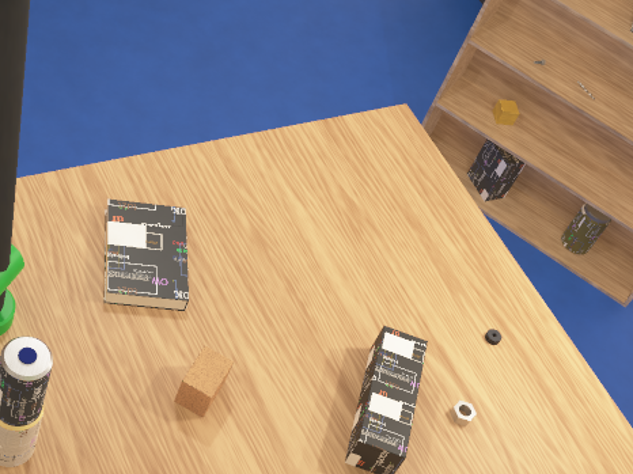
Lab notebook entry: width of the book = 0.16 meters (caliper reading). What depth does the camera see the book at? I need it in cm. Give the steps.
Actual span: about 16.0 cm (as stated)
Edge pixels: (105, 255), (186, 255)
Span in pixels = 186 - 105 = 81 px
Focal length: about 1240 px
Distance from the camera = focal length * actual span / span in pixels = 1240 * 16.0 / 81 = 244.9 cm
